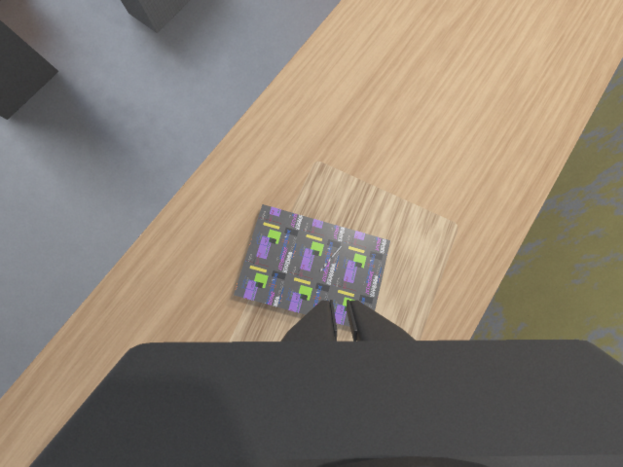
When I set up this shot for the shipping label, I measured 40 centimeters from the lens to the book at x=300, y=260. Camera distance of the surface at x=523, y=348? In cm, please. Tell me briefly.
It's 6.8 centimetres away.

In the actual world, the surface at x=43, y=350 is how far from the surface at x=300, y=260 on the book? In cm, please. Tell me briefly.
It comes to 39.2 centimetres.

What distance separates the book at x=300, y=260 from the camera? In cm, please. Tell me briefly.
It's 40 centimetres away.

